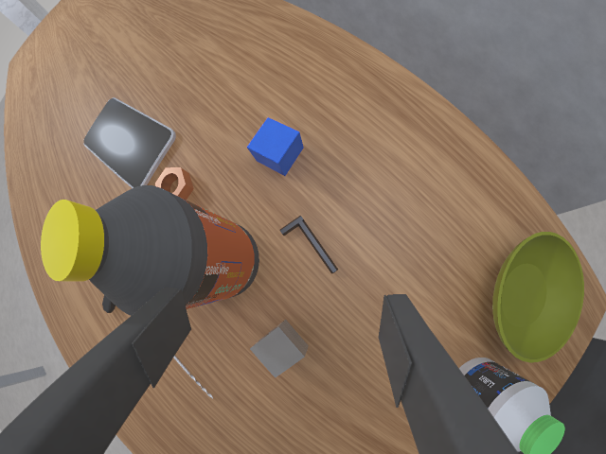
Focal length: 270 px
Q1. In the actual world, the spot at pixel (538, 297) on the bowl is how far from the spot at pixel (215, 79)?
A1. 413 millimetres

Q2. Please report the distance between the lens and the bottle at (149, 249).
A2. 101 millimetres

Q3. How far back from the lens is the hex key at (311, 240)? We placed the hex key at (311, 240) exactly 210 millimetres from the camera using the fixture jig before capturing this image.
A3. 210 millimetres

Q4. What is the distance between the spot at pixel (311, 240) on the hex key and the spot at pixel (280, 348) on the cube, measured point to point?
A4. 85 millimetres

